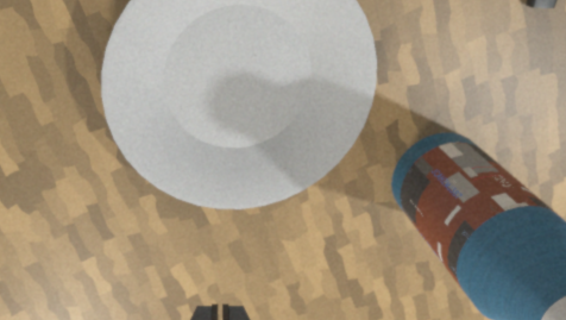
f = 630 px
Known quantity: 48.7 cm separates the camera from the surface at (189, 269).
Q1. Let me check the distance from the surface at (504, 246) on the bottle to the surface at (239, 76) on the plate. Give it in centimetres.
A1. 19.3

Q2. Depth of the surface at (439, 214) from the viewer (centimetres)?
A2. 42

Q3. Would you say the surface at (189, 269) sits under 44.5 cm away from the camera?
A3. no

